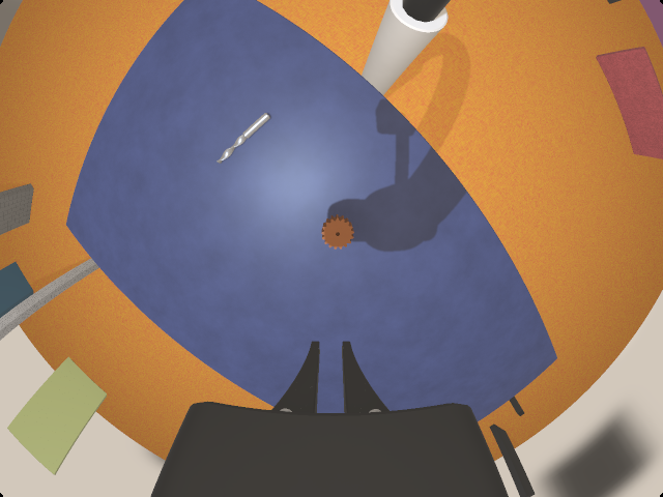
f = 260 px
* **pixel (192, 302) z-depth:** 421 mm
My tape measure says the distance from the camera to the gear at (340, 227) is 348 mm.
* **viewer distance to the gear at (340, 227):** 348 mm
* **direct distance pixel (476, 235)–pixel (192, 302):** 513 mm
